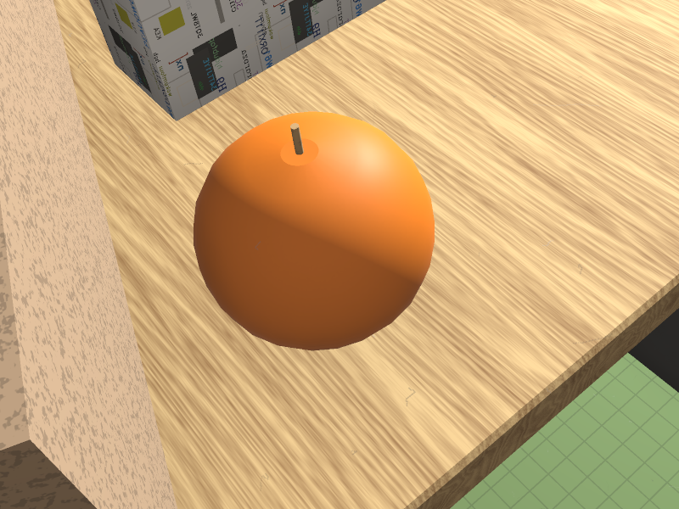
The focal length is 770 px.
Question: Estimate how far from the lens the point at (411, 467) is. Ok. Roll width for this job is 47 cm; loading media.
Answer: 23.9 cm

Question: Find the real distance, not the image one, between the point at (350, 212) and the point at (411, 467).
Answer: 8.3 cm

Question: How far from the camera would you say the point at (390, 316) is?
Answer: 23.8 cm

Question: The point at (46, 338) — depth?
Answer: 15.5 cm

